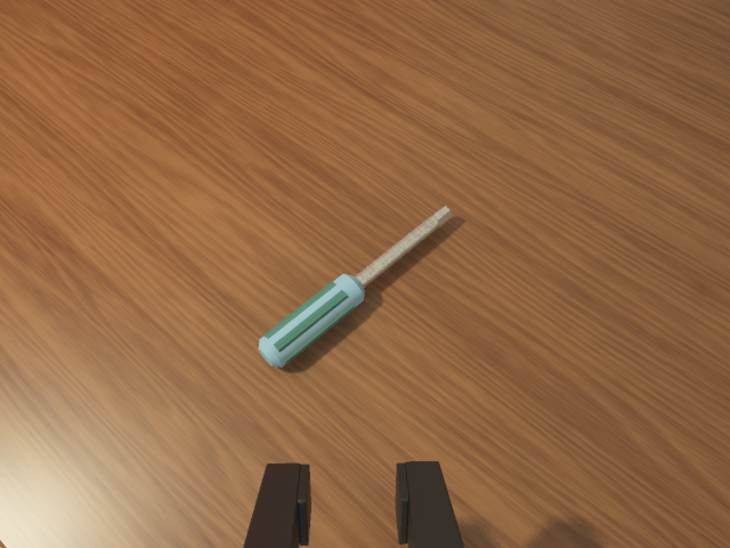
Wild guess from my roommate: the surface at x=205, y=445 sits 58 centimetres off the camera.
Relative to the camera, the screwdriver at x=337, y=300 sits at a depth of 26 centimetres.
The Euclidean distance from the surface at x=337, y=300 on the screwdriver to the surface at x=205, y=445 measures 8 centimetres.
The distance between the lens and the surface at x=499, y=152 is 32 centimetres.
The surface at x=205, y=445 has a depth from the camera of 24 centimetres.
